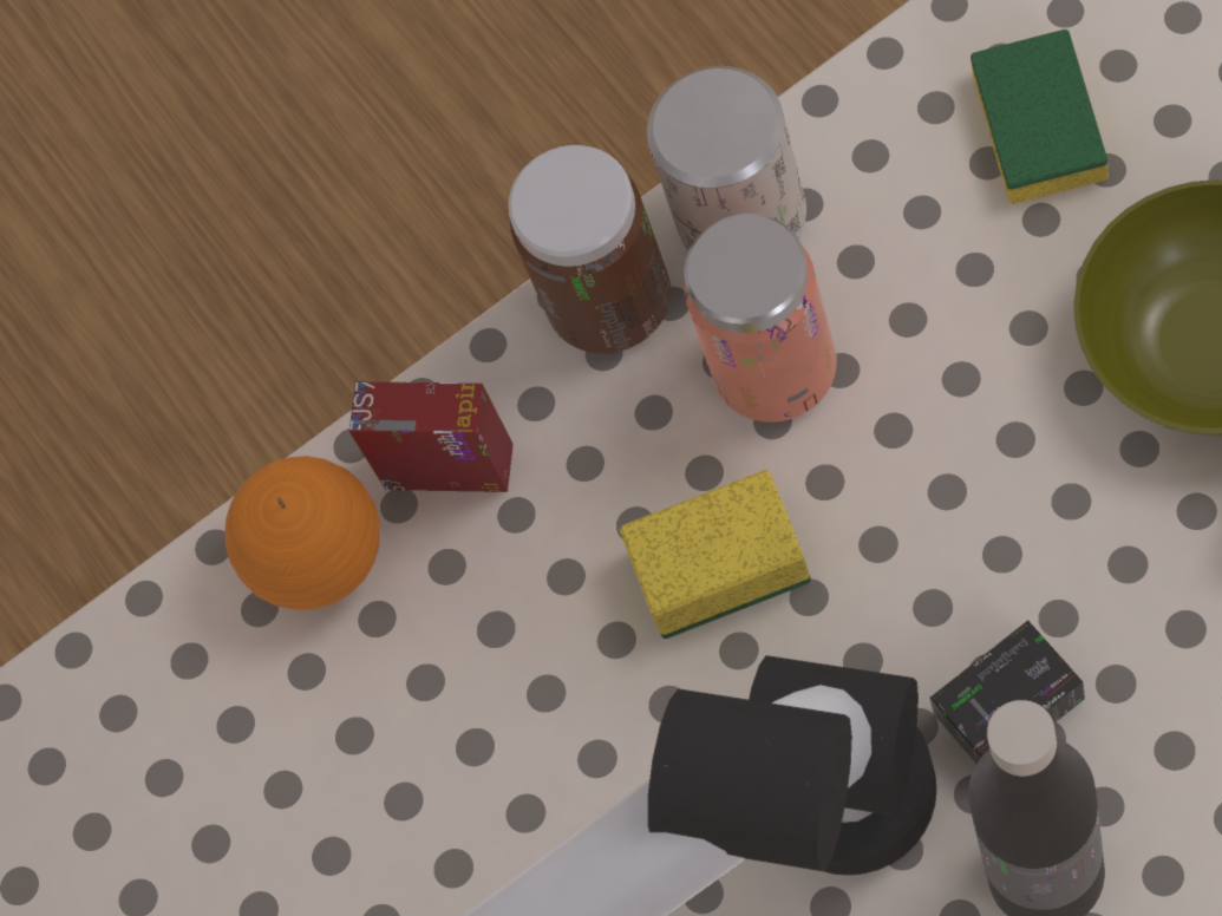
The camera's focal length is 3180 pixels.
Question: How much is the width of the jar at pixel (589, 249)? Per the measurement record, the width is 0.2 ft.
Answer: 0.2 ft

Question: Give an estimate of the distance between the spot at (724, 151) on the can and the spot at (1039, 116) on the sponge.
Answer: 0.6 ft

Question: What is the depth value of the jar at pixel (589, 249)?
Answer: 4.7 ft

